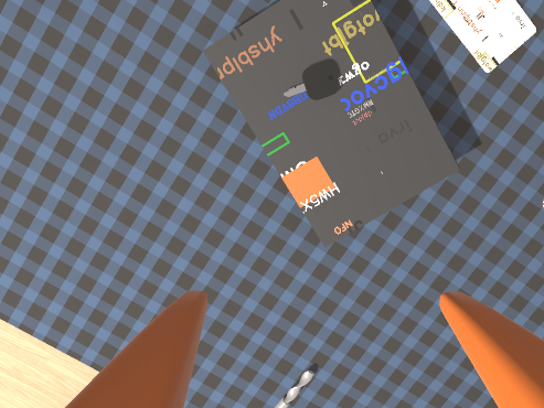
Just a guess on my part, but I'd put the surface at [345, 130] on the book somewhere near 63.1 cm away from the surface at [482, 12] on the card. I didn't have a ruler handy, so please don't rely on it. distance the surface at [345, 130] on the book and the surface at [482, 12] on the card The straight-line distance between the surface at [345, 130] on the book and the surface at [482, 12] on the card is 15.4 cm.
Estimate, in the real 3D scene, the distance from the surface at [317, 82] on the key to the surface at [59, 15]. From the surface at [317, 82] on the key to the surface at [59, 15] it is 22.2 cm.
